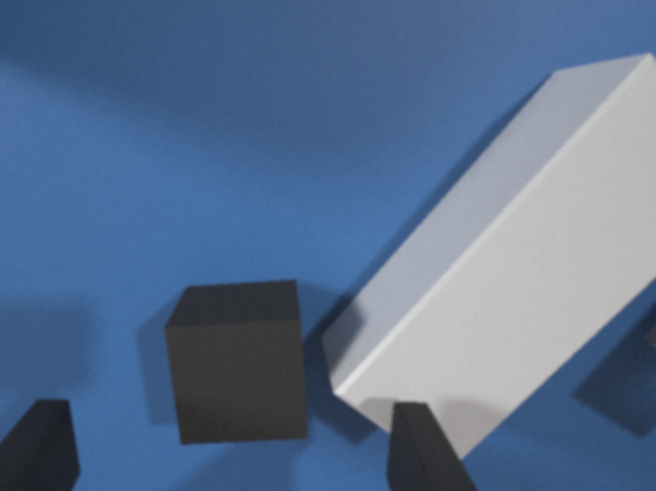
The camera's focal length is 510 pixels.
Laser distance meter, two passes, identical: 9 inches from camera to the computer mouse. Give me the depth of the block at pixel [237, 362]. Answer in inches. 5 inches.
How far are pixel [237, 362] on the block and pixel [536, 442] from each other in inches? 5 inches.
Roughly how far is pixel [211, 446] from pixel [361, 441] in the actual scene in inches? 2 inches.
